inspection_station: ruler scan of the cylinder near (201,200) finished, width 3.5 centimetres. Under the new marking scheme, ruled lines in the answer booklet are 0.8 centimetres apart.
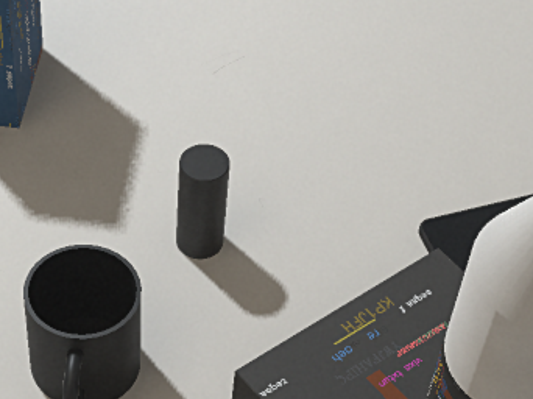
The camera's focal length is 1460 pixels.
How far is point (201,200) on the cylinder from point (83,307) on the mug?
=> 12 centimetres
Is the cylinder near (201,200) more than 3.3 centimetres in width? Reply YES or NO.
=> YES
